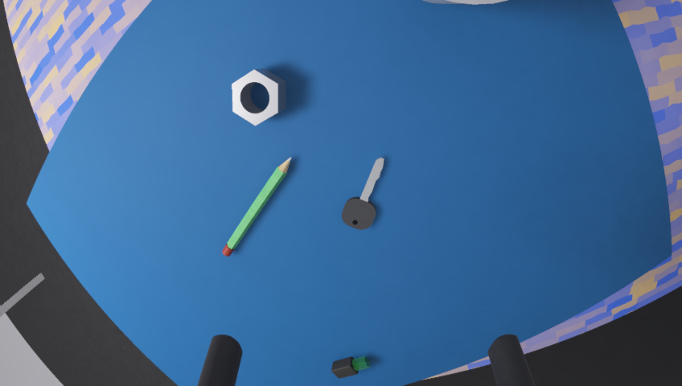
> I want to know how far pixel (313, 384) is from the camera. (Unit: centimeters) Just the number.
34
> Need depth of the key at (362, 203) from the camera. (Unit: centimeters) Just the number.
23.9
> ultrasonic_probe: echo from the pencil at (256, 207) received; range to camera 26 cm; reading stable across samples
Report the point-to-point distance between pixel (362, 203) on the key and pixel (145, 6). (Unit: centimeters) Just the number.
24.2
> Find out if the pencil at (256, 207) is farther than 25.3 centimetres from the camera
yes
